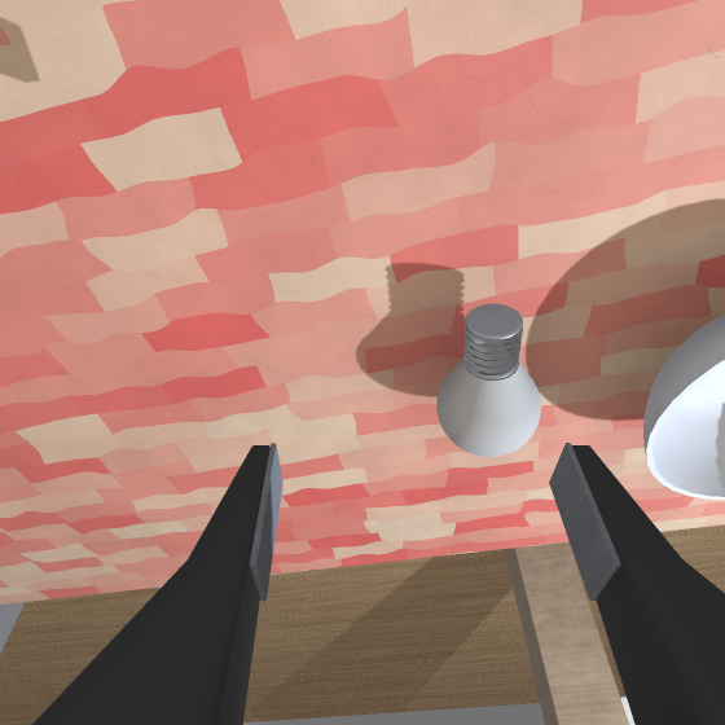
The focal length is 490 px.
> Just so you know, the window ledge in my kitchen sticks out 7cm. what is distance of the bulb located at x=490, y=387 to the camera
Approx. 23cm.
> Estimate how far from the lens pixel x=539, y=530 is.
Approx. 40cm.
